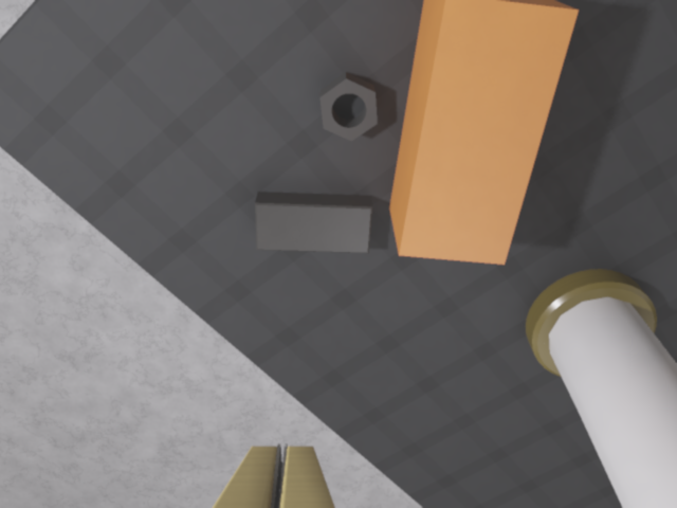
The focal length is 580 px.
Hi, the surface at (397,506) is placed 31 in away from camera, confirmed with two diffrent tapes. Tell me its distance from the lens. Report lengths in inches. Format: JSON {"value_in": 31}
